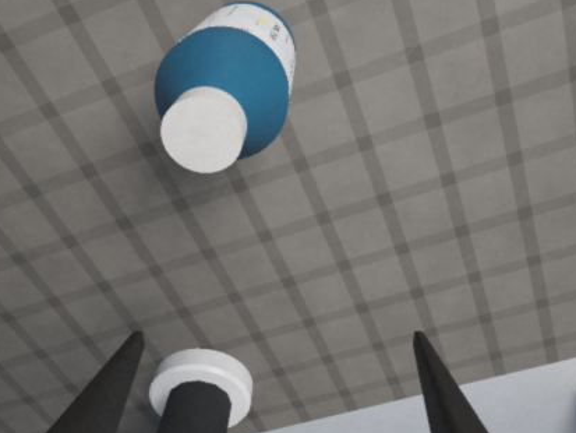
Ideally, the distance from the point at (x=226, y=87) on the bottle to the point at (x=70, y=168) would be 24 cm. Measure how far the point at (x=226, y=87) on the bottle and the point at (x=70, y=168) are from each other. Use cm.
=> ~20.5 cm
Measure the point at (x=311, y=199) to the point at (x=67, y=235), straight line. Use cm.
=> ~18.9 cm
